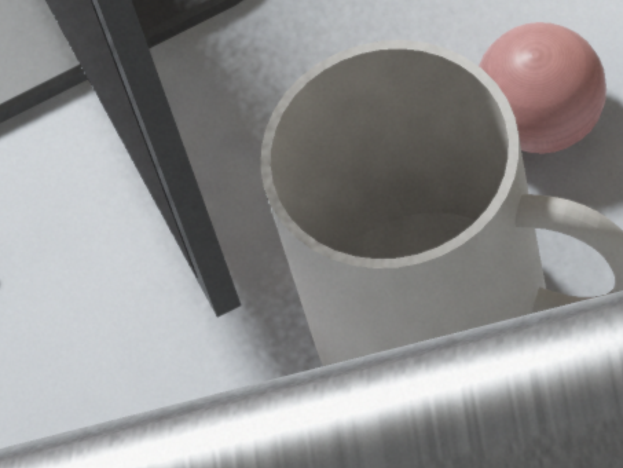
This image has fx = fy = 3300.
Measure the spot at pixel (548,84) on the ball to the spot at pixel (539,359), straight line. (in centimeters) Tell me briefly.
Straight line: 53.1 cm.
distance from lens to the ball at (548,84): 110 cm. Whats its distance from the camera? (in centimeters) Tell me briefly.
The stated value is 110 cm.
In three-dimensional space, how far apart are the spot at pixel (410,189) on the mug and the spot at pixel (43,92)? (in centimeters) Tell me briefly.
I get 14.4 cm.
